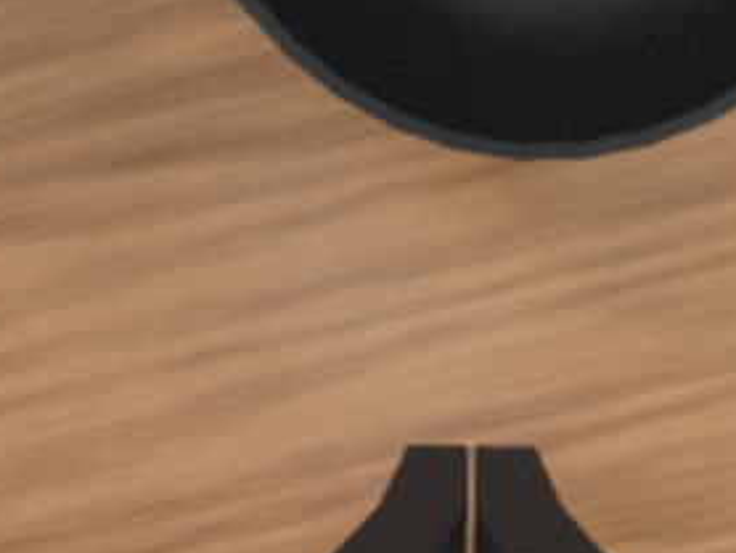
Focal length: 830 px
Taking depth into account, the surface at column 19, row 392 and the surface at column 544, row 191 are 6 in apart.
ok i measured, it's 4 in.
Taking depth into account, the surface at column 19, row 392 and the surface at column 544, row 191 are 4 in apart.
